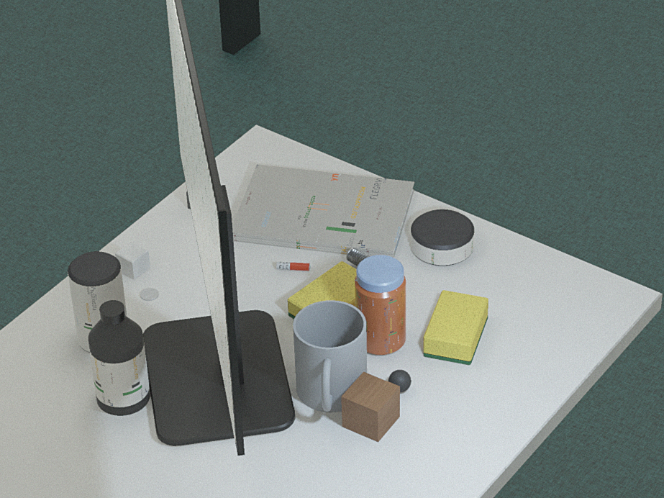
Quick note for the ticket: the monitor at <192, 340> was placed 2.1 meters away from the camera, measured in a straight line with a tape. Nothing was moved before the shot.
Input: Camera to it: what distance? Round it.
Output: 2.1 meters.
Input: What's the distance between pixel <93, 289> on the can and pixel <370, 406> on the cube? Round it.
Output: 0.3 meters.
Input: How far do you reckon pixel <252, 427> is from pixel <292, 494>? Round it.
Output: 0.1 meters.
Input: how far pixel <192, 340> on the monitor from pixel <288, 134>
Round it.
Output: 1.5 meters.
